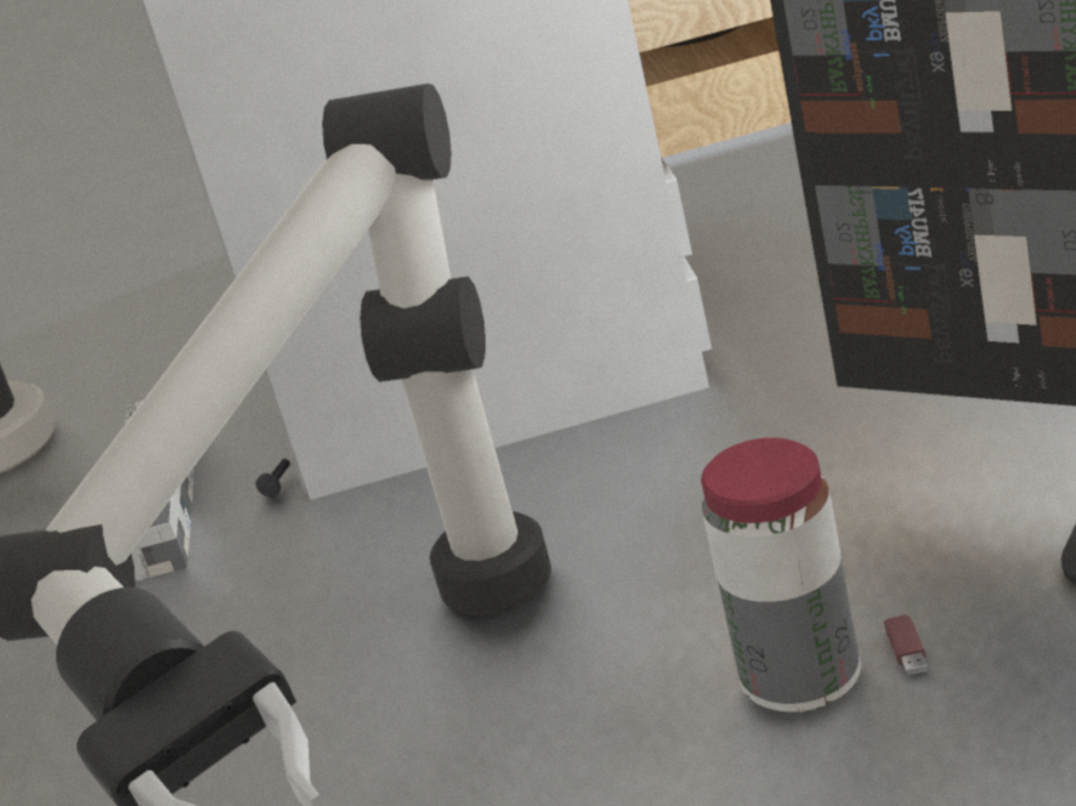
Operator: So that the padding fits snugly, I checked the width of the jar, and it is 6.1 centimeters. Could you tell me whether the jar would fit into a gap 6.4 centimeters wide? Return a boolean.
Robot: True
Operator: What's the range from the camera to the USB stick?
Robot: Approximately 93.8 centimeters
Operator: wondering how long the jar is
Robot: Approximately 13.9 centimeters
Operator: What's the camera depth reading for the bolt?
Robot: Approximately 121.7 centimeters
